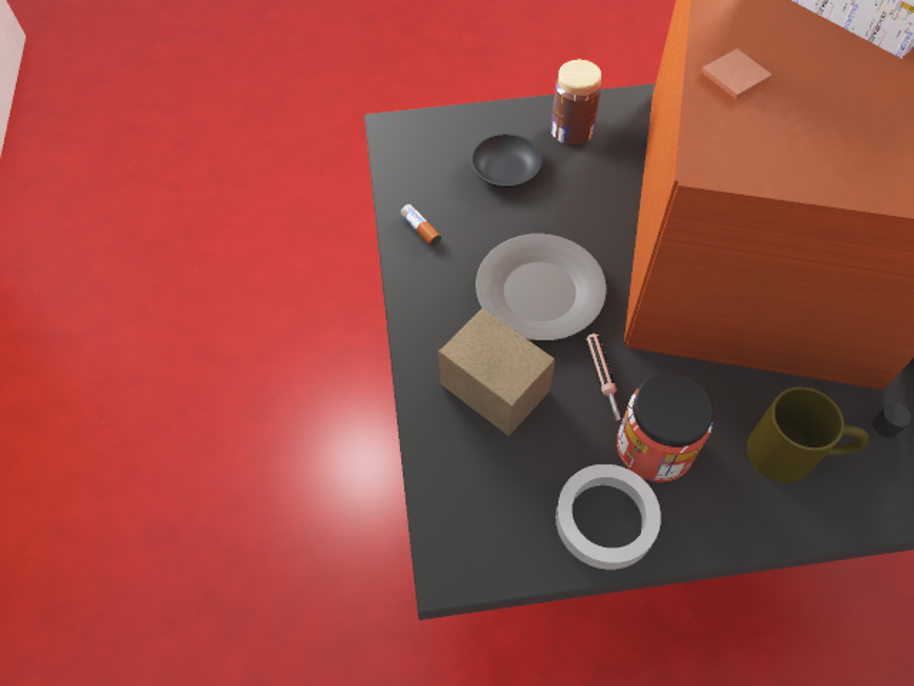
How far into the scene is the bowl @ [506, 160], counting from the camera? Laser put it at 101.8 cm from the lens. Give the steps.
Depth = 101.8 cm (your figure)
There's nothing to calculate: the depth is 101.8 cm.
